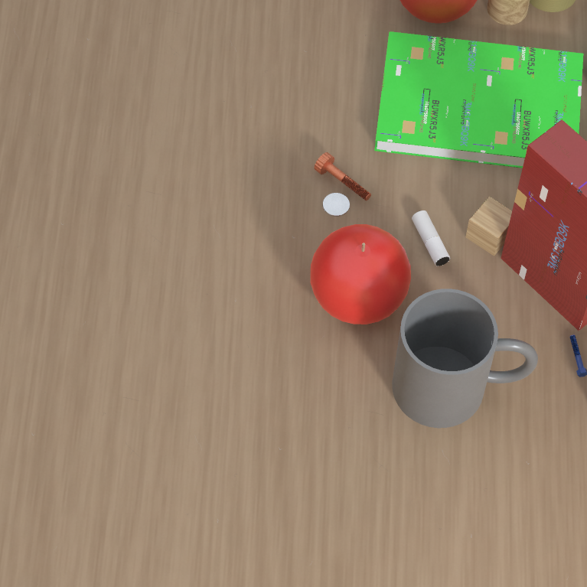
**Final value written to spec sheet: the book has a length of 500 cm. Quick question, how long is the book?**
It looks closer to 18 cm, so I'd double-check that 500 cm.

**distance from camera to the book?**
159 cm

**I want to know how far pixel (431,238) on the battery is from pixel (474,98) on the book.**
15 cm

